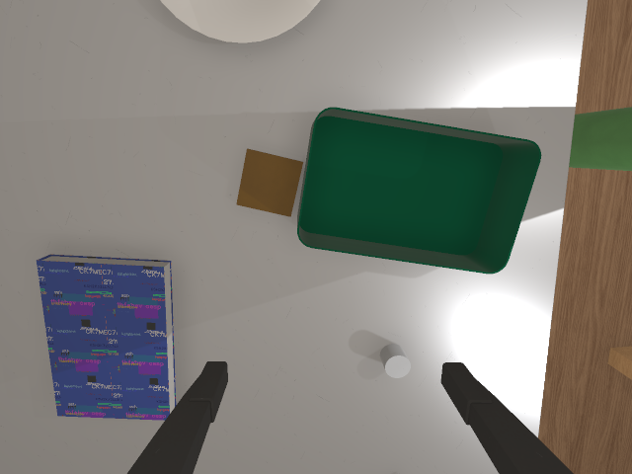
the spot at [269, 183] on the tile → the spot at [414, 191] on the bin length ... 18.3 centimetres
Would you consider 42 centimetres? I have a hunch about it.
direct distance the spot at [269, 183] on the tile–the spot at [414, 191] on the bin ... 18.3 centimetres
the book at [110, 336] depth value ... 43.3 centimetres
